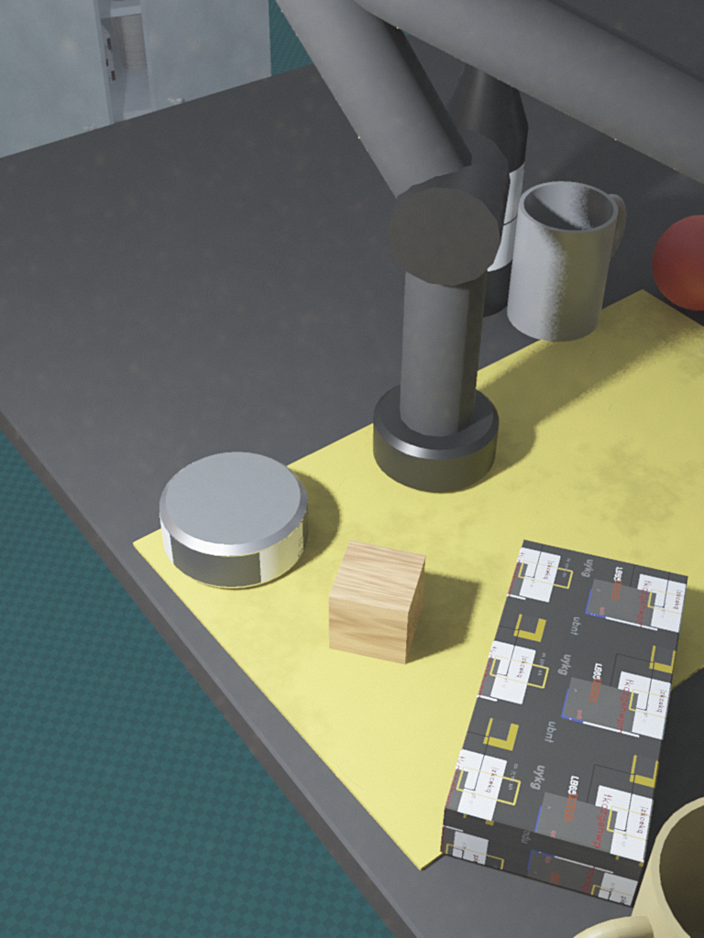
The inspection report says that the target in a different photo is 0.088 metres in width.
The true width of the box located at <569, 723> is 0.089 metres.
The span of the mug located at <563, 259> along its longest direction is 0.111 metres.
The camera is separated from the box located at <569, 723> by 0.597 metres.
